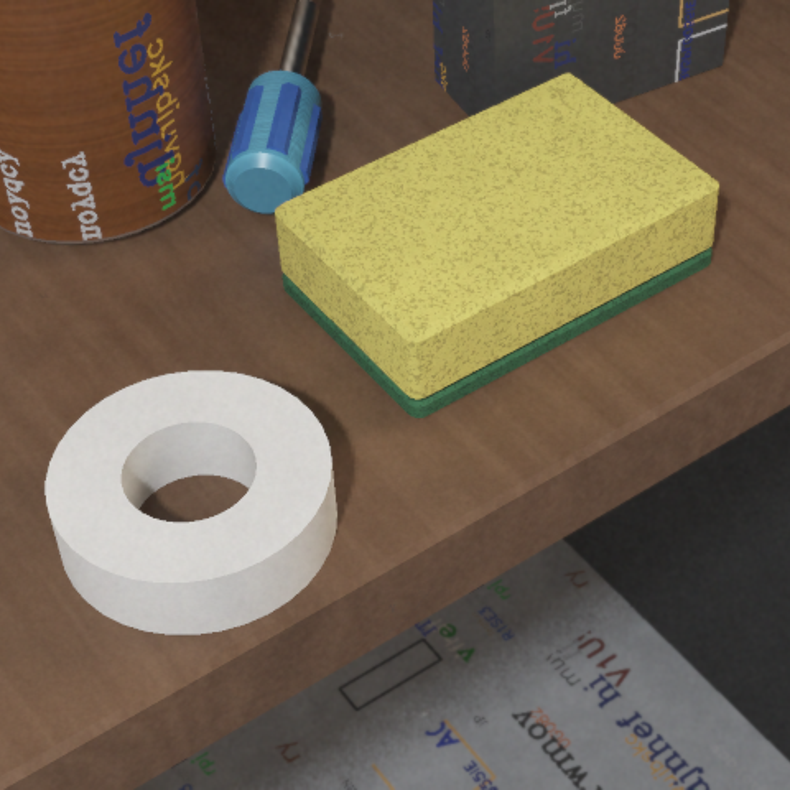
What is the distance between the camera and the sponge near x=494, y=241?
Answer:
Approx. 46.1 centimetres.
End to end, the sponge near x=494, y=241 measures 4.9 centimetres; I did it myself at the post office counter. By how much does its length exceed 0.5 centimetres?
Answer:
4.4 centimetres.
